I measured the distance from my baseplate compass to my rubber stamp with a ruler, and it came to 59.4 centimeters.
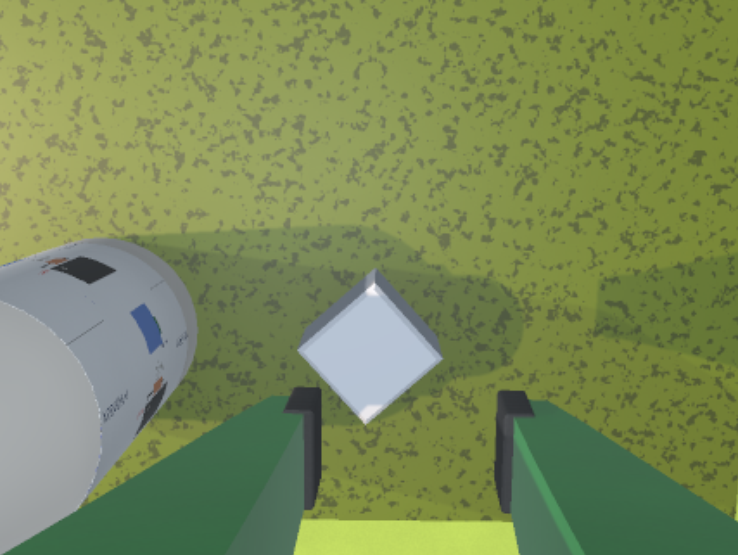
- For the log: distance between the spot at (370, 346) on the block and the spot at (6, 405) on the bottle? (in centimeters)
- 11.4 centimeters
